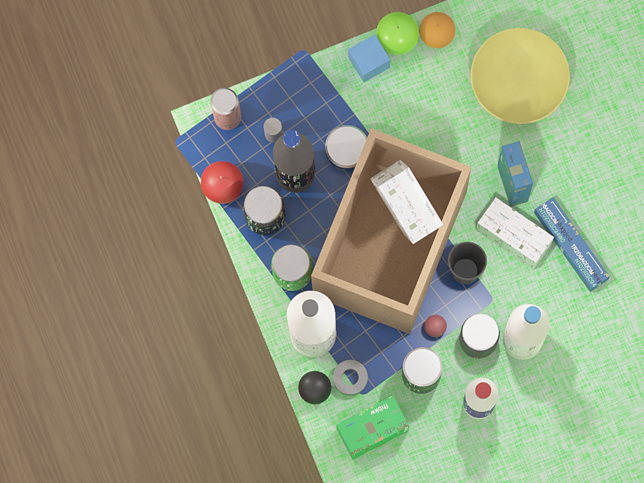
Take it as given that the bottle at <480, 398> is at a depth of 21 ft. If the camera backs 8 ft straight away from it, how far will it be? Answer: 29 ft.
